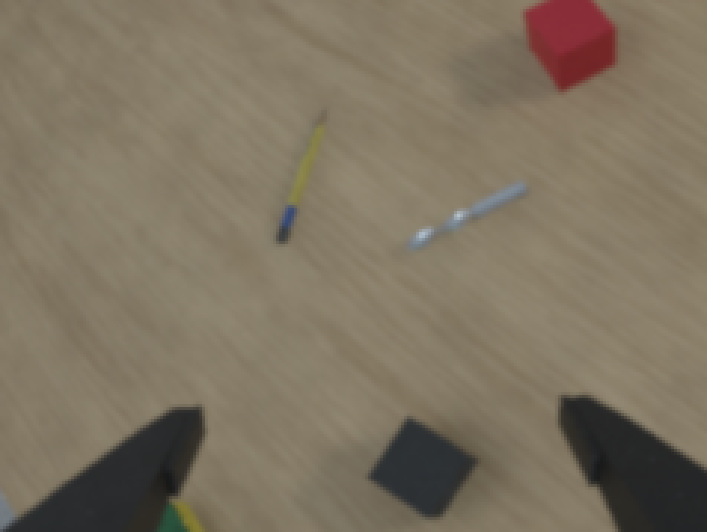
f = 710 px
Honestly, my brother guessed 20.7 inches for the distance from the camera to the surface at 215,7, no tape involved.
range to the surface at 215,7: 28 inches.
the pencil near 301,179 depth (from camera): 23.5 inches.
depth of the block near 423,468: 17.7 inches.
